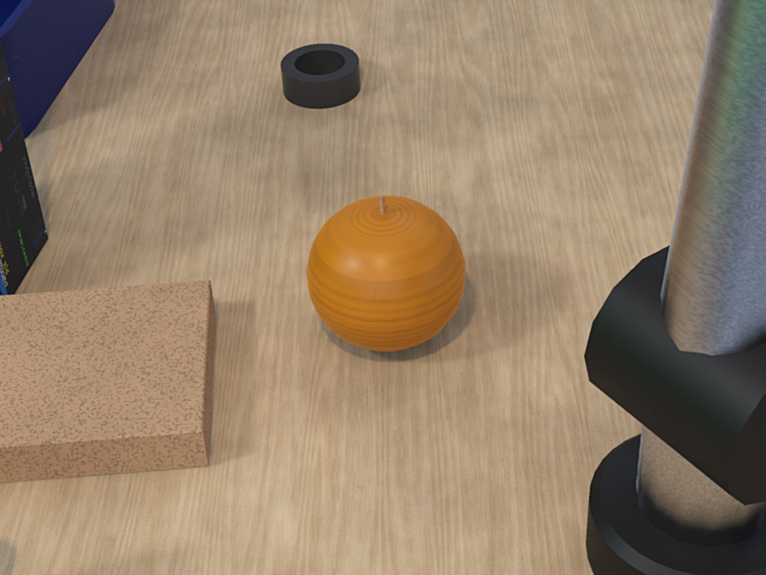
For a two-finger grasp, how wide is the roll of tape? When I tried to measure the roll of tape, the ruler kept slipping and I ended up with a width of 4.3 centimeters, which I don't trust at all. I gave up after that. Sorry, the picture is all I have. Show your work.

Distance from the camera: about 85.6 cm
Edges: (281, 80), (359, 72)
Span in the image = sqrt((359 - 281)^2 + (80 - 72)^2) = 78 px
Focal length: about 1370 px
Real span = distance from the camera * span in the image / focal length = 85.6 * 78 / 1370 = 4.9 cm
